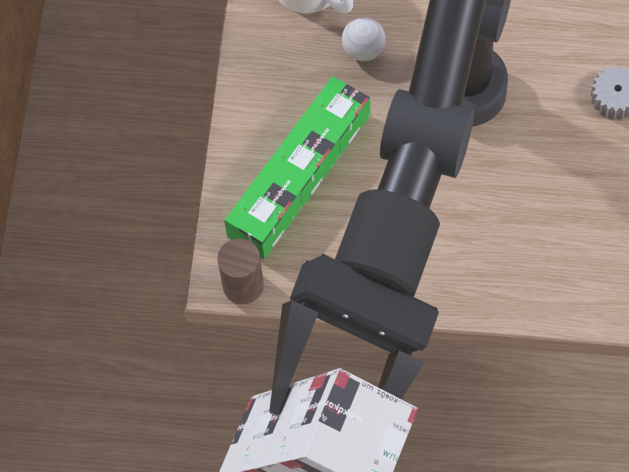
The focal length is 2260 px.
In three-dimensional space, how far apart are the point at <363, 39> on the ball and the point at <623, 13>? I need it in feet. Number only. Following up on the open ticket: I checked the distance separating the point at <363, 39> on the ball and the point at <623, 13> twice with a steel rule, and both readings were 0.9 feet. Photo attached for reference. 0.9
